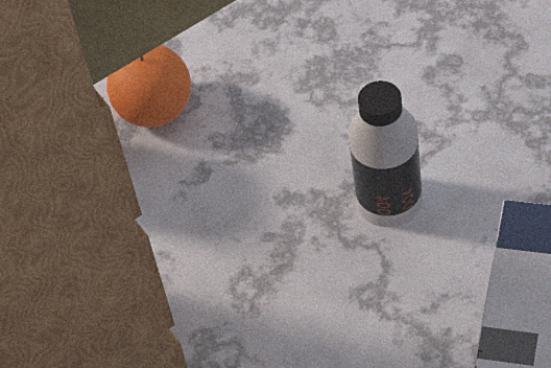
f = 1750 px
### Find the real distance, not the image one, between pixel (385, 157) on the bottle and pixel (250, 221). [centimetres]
13.6

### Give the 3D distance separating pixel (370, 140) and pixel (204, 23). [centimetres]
26.5

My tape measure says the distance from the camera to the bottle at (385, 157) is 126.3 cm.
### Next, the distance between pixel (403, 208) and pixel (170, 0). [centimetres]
52

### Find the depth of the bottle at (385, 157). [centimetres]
126.3

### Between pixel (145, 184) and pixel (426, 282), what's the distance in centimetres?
24.1

